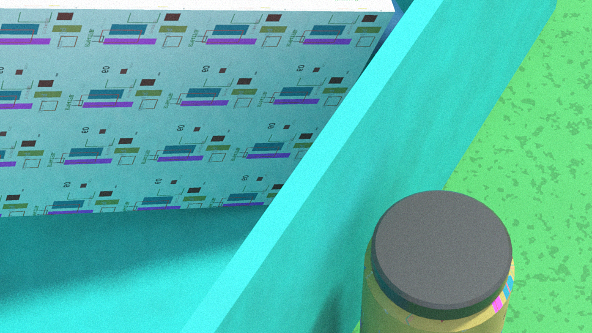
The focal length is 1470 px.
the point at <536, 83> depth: 1.013 m
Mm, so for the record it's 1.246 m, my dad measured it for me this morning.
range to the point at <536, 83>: 1.246 m
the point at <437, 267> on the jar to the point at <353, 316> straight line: 0.18 m
